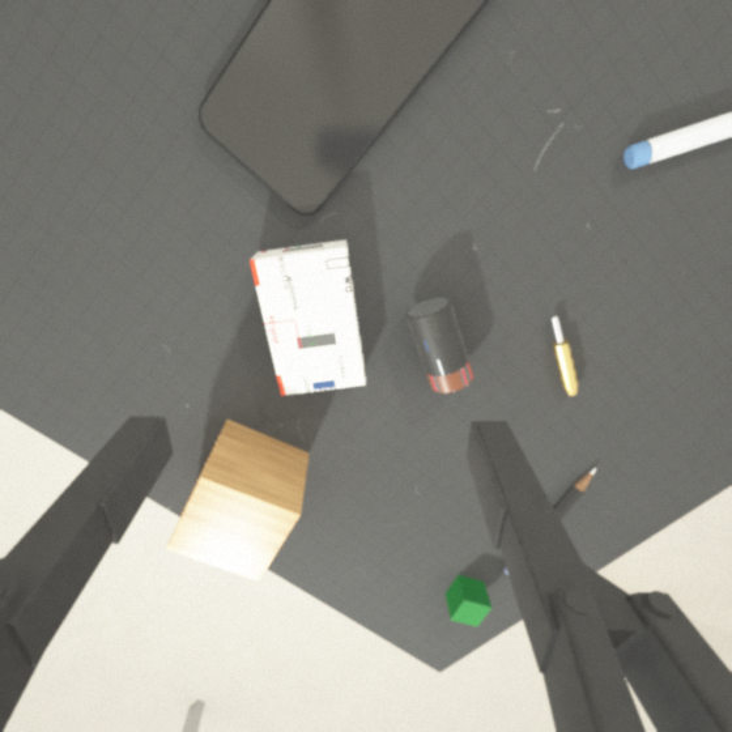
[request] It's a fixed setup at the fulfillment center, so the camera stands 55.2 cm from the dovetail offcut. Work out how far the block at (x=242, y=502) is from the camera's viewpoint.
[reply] Roughly 25 cm
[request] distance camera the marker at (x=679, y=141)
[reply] Roughly 22.3 cm
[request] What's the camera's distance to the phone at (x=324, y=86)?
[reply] Roughly 21.1 cm
